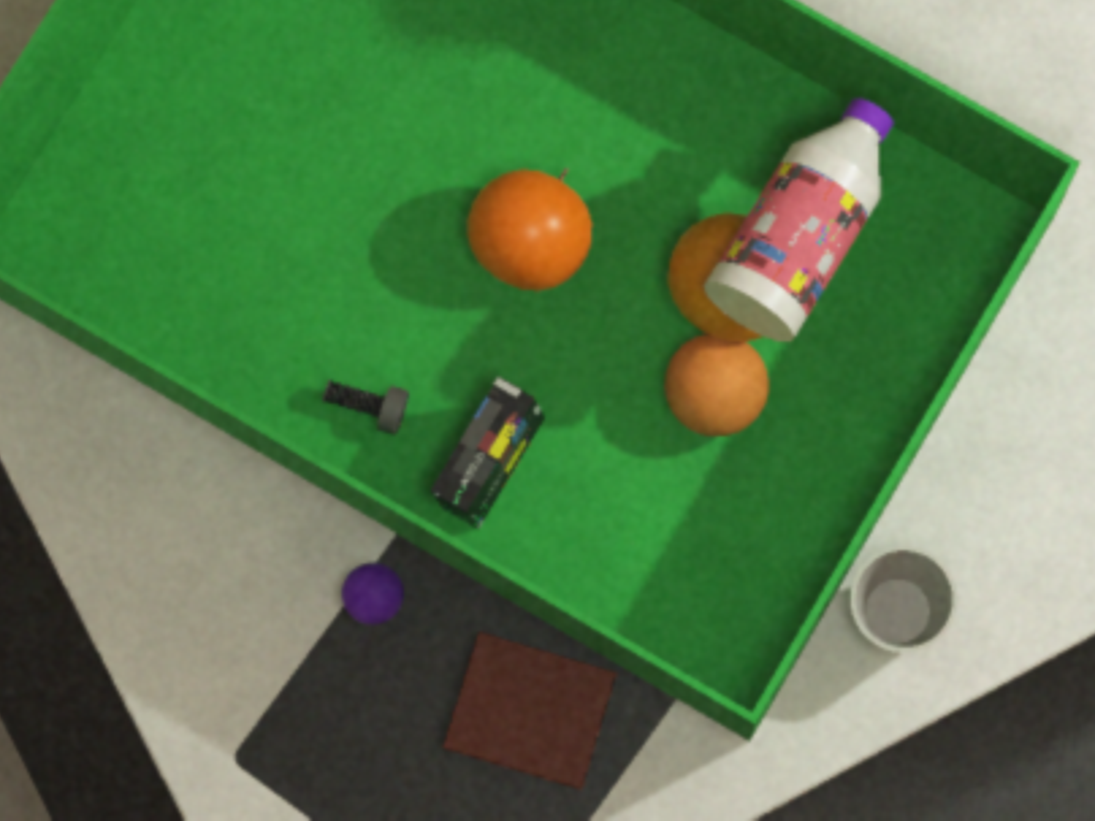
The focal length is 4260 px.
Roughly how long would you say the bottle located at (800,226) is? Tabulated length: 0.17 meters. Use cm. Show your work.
Actual size = 17.0 cm (your figure)
There's nothing to calculate: the length is 17.0 cm.
